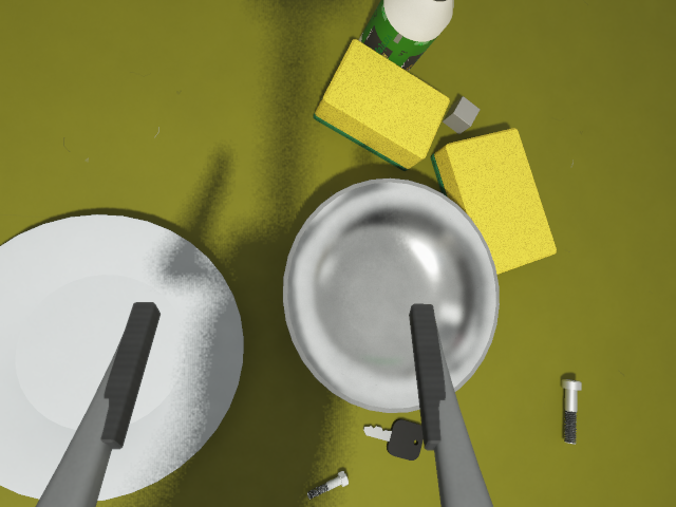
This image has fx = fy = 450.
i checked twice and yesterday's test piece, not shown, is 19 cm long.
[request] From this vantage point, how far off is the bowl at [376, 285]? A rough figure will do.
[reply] 36 cm
